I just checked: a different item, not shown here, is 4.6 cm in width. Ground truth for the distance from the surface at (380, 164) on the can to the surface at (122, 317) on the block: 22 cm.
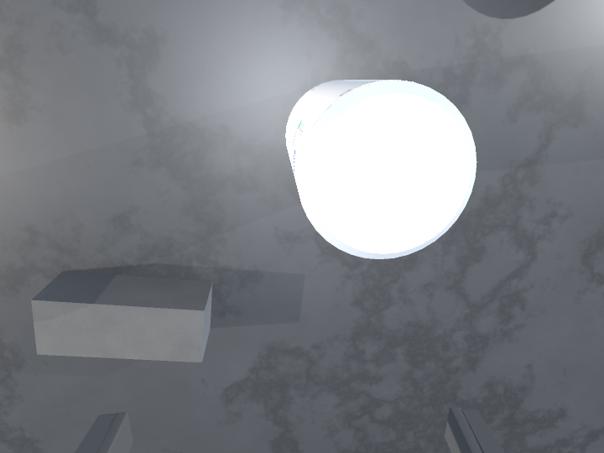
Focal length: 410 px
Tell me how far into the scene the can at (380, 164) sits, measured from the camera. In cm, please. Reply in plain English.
In camera coordinates, the can at (380, 164) has a depth of 17 centimetres.
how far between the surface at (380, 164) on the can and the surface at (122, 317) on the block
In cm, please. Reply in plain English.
The Euclidean distance from the surface at (380, 164) on the can to the surface at (122, 317) on the block measures 22 centimetres.
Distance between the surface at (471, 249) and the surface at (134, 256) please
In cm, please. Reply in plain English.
Measured in 3D, the distance from the surface at (471, 249) to the surface at (134, 256) is 27.5 centimetres.
